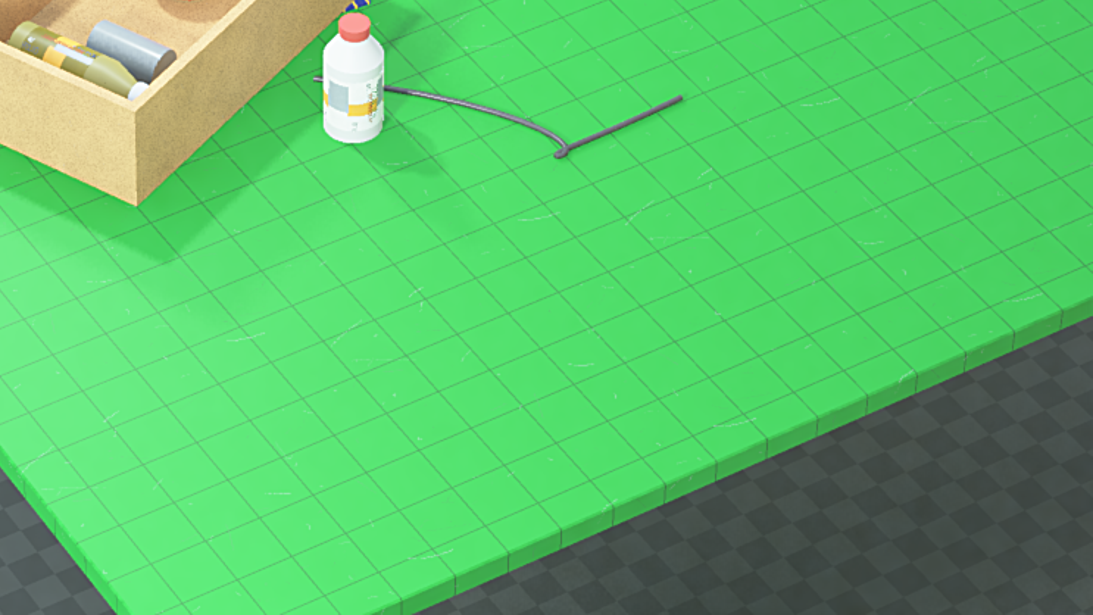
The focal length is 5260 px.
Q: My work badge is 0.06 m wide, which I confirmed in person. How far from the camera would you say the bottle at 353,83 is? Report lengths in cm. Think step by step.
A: True size ~ 5.7 cm
Edges: (324, 77), (383, 77)
Size in the image = 383 - 324 = 59 px
Distance from the camera = focal length * true size / size in the image = 5260 * 5.7 / 59 = 508.2 cm
